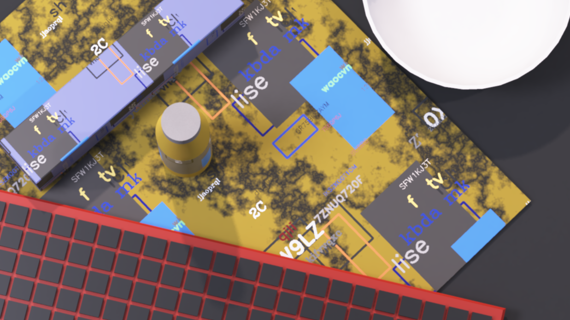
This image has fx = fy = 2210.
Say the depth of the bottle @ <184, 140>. About 5.5 feet
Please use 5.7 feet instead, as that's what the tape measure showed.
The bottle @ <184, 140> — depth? 5.7 feet
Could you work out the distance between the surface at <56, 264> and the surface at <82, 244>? About 0.1 feet
